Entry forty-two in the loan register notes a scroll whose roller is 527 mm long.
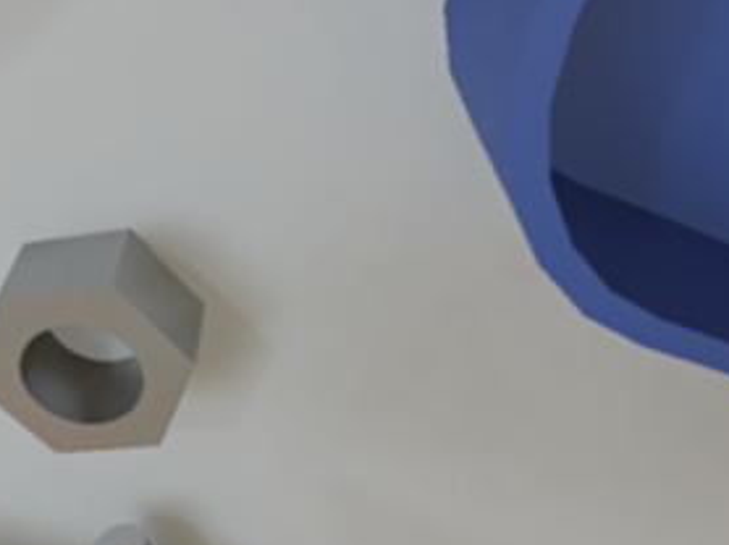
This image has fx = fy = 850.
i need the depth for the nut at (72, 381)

About 165 mm.

